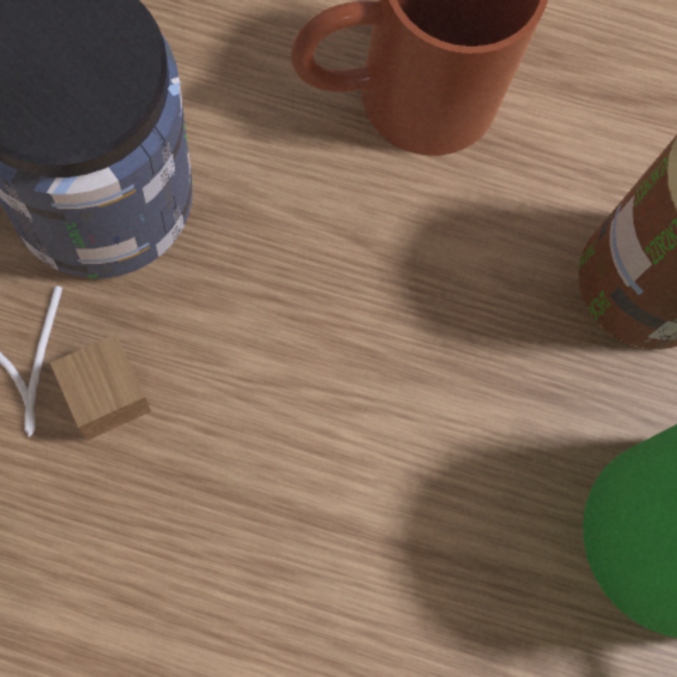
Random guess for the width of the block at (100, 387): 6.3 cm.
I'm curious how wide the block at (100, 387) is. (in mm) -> 29 millimeters
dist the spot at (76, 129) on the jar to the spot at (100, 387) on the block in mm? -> 118 millimeters
